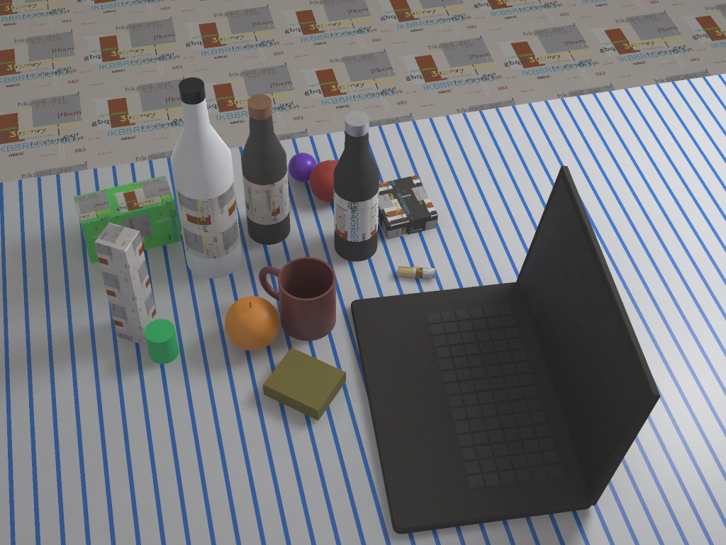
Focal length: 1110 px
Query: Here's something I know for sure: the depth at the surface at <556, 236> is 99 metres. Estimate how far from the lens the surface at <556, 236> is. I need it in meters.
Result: It looks closer to 1.35 metres, so I'd double-check that 99 metres.
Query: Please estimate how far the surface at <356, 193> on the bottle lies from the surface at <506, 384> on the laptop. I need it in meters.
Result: 0.31 metres.
